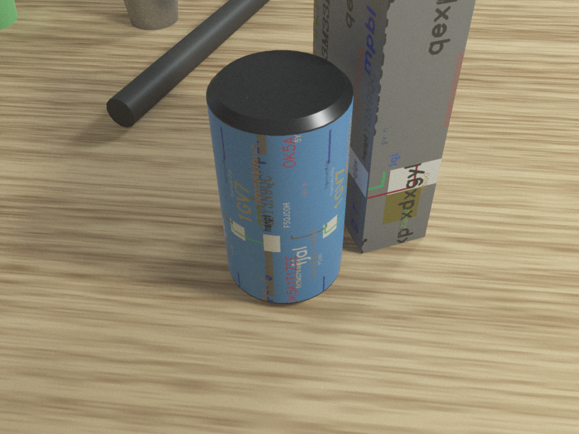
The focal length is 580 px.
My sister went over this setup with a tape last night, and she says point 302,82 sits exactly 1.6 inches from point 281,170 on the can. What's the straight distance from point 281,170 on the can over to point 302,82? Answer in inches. 1.6 inches.
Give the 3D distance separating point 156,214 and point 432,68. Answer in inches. 7.6 inches.
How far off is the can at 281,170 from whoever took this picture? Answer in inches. 9.8 inches.
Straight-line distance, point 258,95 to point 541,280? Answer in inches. 7.7 inches.
